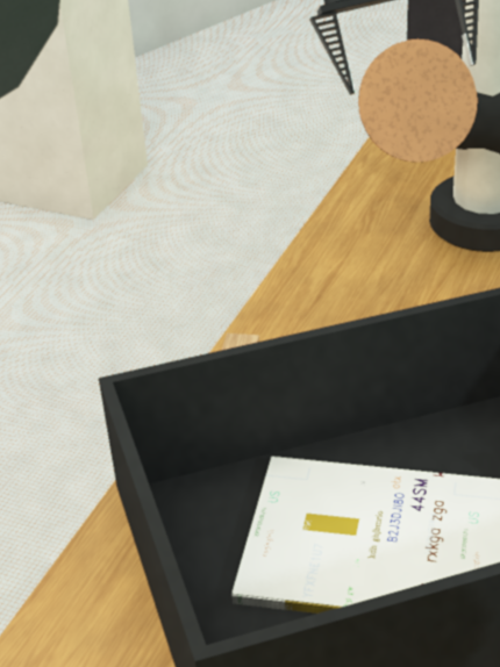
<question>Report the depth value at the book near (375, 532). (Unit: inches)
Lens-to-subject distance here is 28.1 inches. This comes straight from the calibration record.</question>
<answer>28.1 inches</answer>
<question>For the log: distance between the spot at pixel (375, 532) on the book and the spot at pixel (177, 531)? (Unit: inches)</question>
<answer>4.7 inches</answer>
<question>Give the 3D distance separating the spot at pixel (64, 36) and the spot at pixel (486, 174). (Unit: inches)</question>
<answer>49.9 inches</answer>
